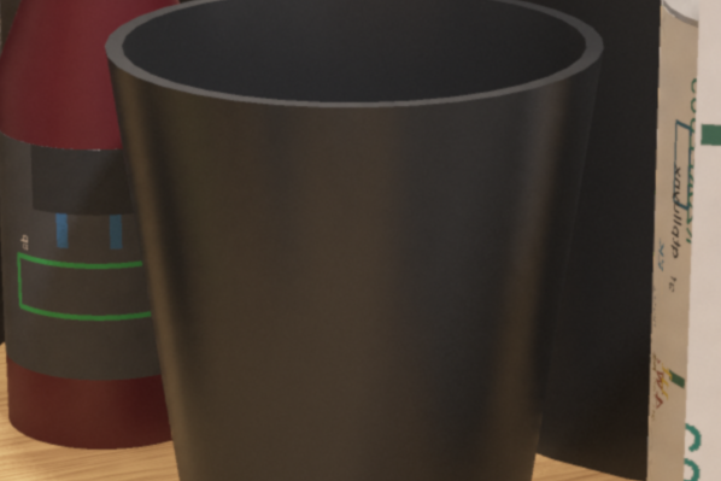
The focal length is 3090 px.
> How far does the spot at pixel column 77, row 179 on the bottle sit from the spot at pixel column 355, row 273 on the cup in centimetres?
10.2 centimetres
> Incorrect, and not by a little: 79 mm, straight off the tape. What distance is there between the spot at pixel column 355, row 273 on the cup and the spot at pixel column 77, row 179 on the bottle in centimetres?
7.9 centimetres
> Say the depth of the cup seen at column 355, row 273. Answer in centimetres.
40.1 centimetres
